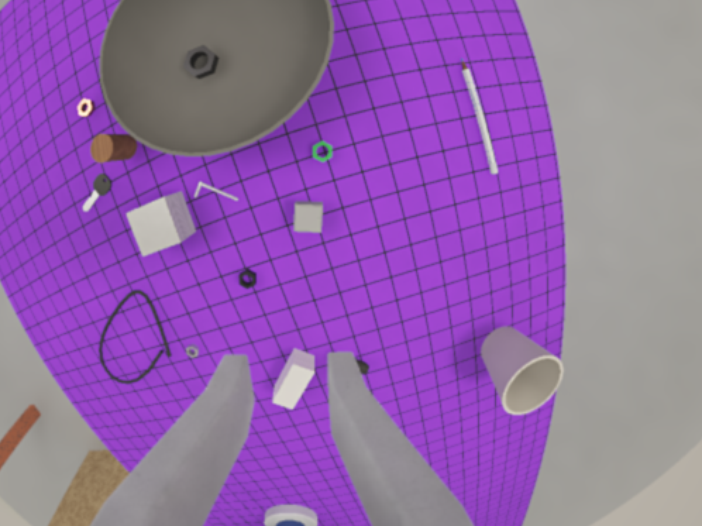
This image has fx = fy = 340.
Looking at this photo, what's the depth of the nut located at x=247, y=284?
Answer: About 30.7cm.
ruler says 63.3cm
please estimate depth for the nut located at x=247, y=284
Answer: From what you told me, 63.3cm.
